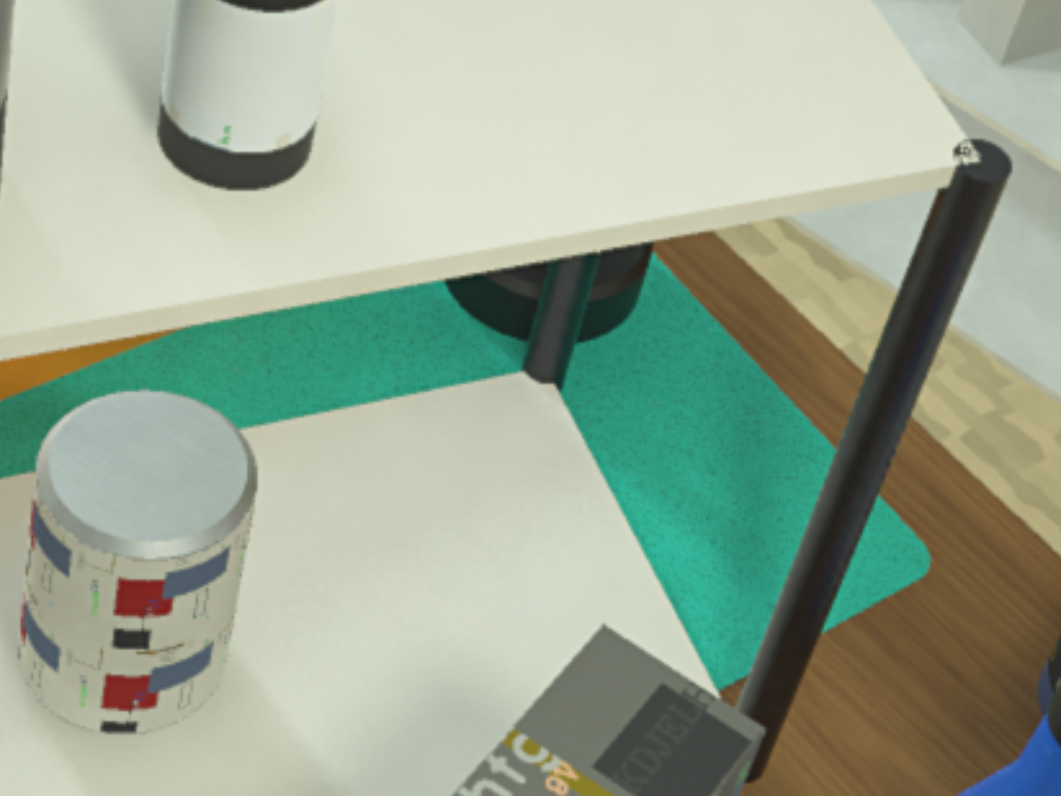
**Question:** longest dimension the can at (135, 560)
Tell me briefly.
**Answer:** My estimate is 12.4 centimetres.

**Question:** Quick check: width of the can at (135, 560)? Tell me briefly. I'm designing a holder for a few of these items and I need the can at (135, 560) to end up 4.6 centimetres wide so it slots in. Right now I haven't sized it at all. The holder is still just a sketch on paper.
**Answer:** Close to 7 centimetres.

